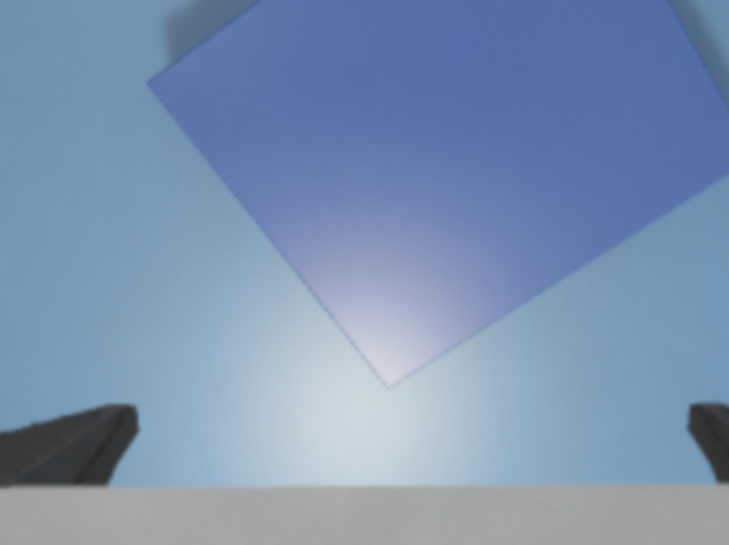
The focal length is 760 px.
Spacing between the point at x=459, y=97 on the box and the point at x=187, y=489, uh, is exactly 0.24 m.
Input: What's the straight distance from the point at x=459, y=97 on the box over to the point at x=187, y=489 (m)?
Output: 0.24 m
